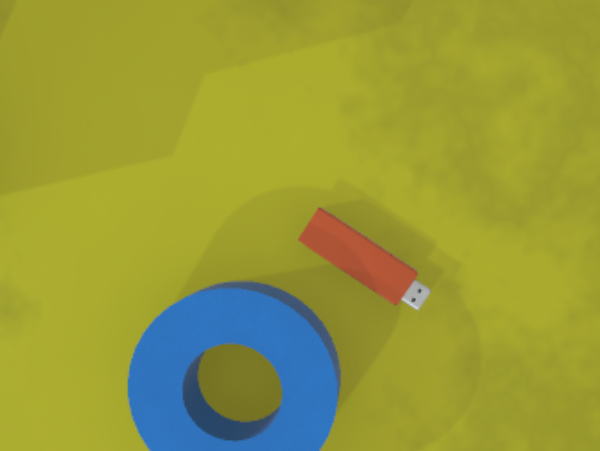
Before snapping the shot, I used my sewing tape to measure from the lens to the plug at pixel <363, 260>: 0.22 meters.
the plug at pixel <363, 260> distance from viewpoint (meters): 0.22
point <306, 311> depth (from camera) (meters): 0.22
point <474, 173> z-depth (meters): 0.22
